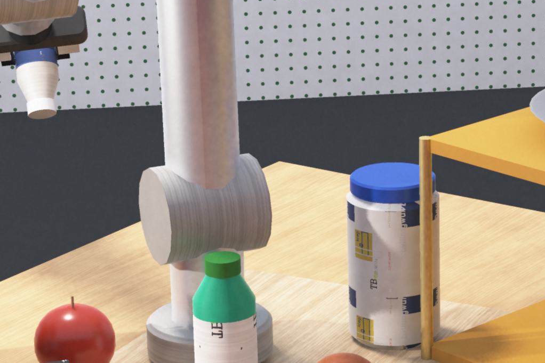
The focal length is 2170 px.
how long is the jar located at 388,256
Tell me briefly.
Approximately 0.16 metres.
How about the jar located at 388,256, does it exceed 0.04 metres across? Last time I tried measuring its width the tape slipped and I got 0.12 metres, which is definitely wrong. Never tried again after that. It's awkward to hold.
Yes.
